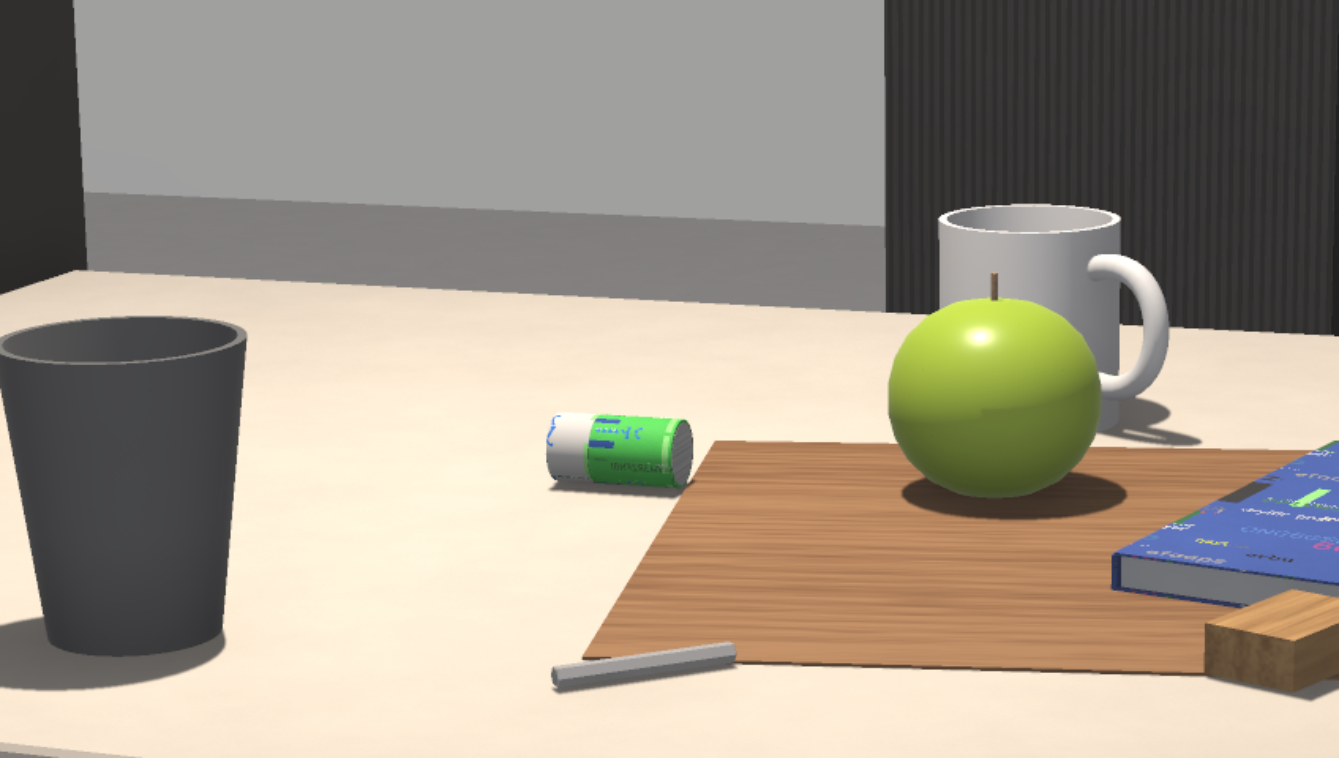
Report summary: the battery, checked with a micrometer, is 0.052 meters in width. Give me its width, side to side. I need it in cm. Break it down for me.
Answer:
Actual span: about 5.2 cm (given)
There's nothing to calculate: the width is 5.2 cm.
